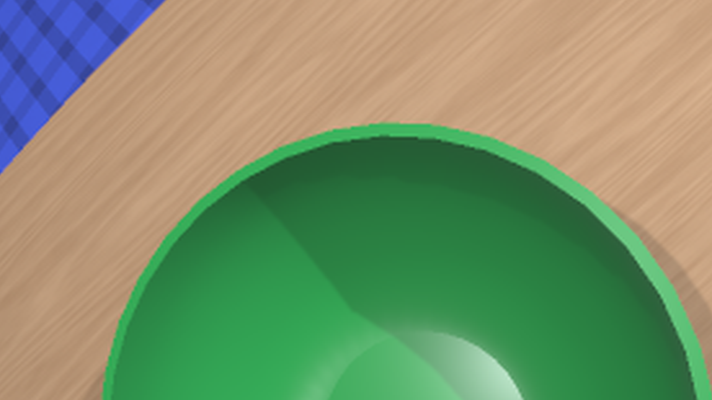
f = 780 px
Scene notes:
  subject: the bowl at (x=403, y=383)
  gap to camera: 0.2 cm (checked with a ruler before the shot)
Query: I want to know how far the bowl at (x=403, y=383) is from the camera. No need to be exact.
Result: Roughly 0.2 metres. The 0.2 cm figure must have the wrong number or unit.
